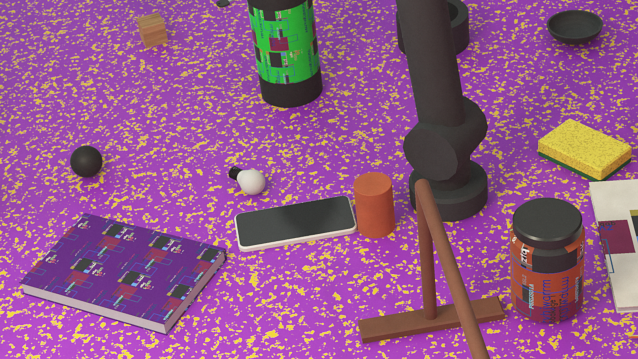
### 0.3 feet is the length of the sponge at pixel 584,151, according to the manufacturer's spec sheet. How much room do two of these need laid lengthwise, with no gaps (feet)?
That comes to 0.6 feet.

